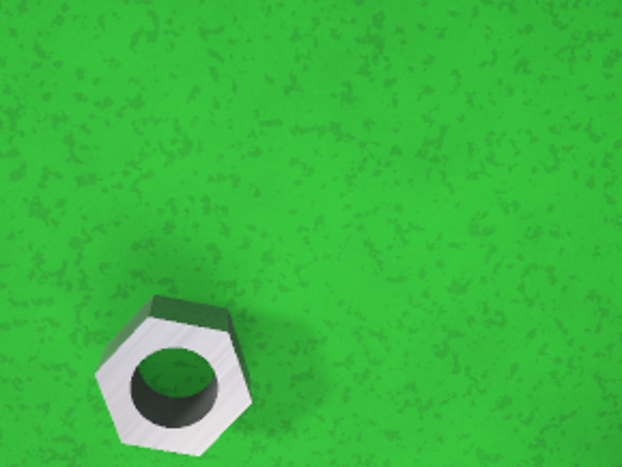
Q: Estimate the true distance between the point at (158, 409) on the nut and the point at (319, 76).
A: About 8.9 centimeters.
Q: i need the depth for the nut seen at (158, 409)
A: About 19.7 centimeters.
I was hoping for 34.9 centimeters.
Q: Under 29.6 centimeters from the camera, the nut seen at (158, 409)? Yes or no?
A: Yes.
